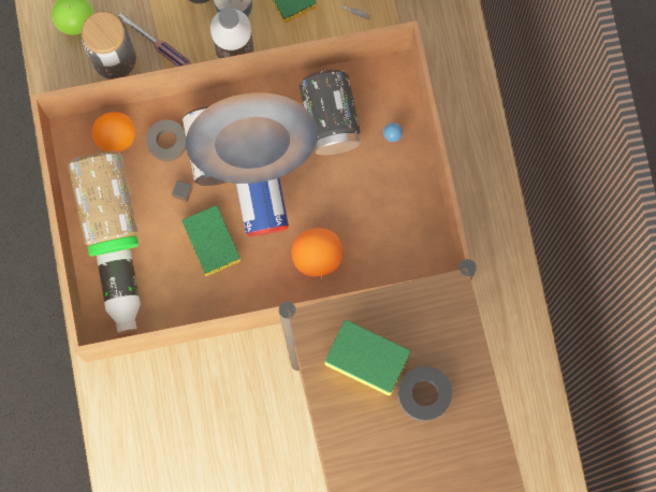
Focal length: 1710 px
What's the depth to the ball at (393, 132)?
Maybe 2.67 m.
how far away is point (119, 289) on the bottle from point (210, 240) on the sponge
0.16 m or so.
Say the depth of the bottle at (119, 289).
The camera is 2.6 m from the bottle at (119, 289).
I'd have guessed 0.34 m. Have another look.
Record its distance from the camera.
Roughly 2.6 m from the viewpoint.
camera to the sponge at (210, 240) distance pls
Approximately 2.64 m.
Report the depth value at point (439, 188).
About 2.68 m from the camera.
